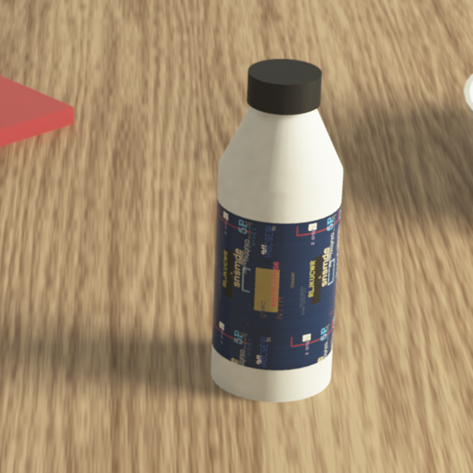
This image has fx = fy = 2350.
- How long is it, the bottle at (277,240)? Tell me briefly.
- The overall length of the bottle at (277,240) works out to 14.4 centimetres.
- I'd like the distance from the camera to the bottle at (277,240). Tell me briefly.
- The depth of the bottle at (277,240) is 95.4 centimetres.
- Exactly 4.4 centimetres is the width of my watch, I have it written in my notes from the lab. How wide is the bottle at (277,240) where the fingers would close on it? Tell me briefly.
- Edge to edge, the bottle at (277,240) spans 5.1 centimetres.
